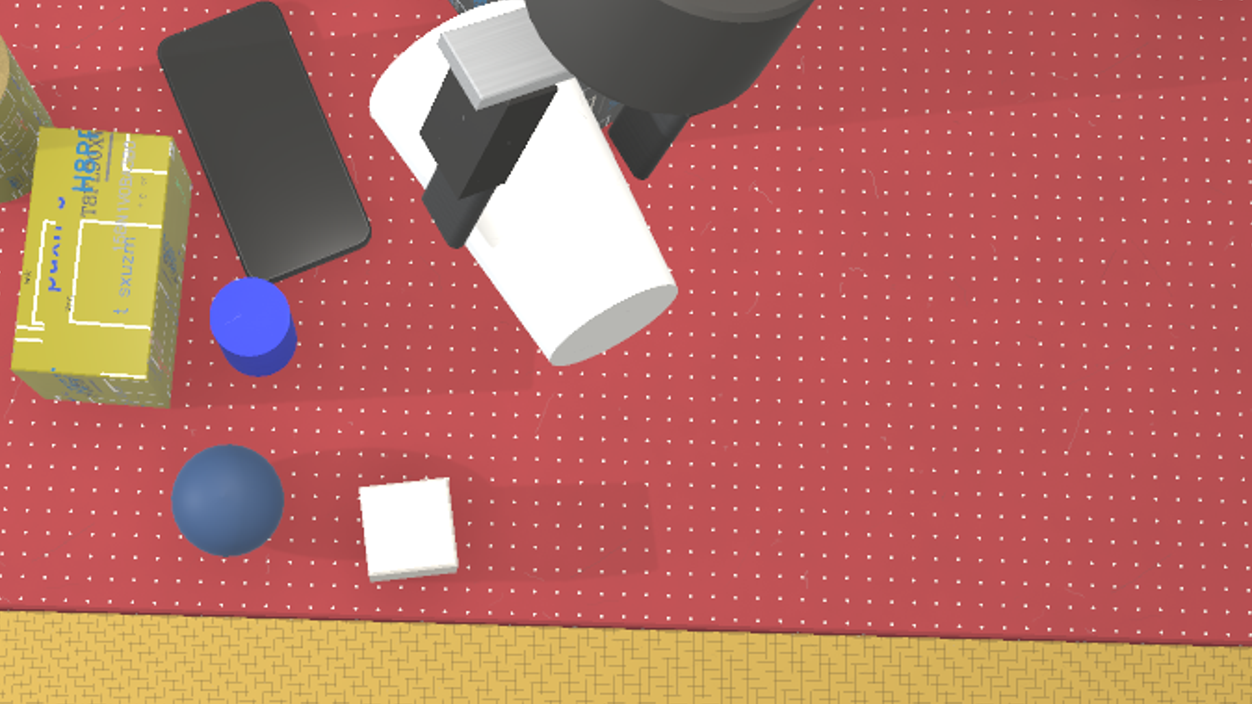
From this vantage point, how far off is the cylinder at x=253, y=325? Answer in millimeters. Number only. 889
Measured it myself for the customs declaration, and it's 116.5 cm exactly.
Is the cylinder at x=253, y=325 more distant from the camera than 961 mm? yep
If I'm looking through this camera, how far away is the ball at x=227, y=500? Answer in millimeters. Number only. 1144
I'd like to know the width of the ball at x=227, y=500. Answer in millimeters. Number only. 72
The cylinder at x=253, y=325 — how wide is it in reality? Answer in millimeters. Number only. 52
